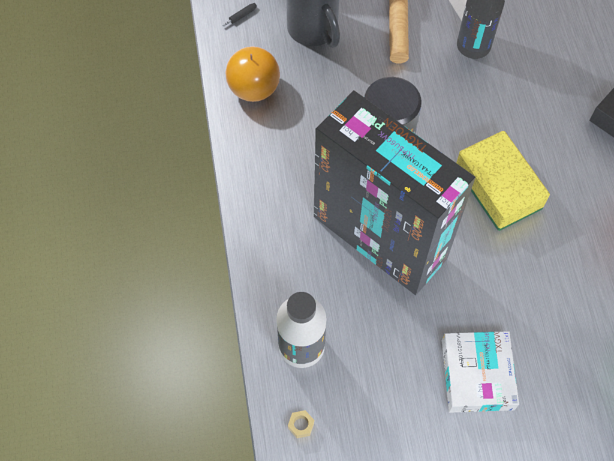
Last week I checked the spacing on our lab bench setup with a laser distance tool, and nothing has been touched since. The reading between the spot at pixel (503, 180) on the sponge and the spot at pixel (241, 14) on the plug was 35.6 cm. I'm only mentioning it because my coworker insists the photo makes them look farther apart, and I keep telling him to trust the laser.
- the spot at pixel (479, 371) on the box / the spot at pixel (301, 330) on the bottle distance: 18 cm
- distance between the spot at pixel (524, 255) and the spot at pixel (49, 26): 140.1 cm
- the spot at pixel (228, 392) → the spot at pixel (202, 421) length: 6.6 cm
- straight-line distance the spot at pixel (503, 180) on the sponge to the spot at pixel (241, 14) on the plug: 35.6 cm
